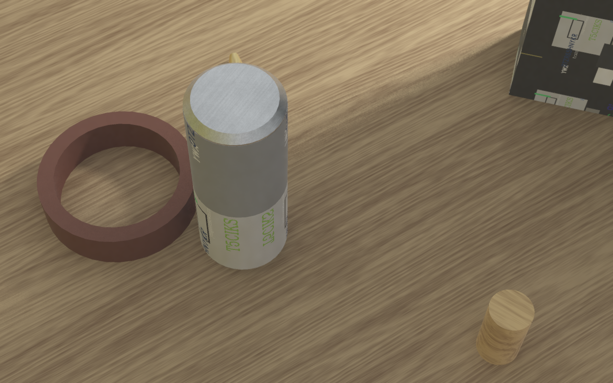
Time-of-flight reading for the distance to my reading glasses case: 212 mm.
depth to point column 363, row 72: 701 mm
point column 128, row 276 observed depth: 611 mm
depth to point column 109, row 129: 646 mm
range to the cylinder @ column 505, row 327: 547 mm
